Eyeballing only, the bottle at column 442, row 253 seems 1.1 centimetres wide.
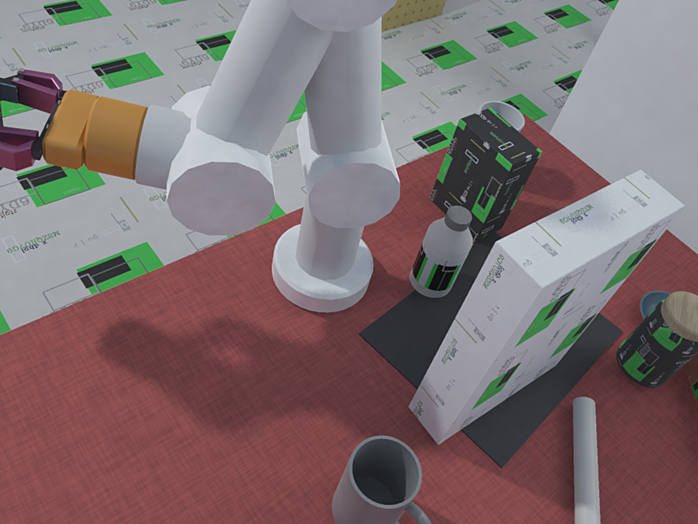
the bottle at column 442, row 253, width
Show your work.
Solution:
Depth ≈ 80.1 cm
Edges: (422, 241), (464, 260)
Apparent size = sqrt((464 - 422)^2 + (260 - 241)^2) = 46 px
Focal length ≈ 660 px
Actual size = depth * apparent size / focal length = 80.1 * 46 / 660 = 5.6 cm
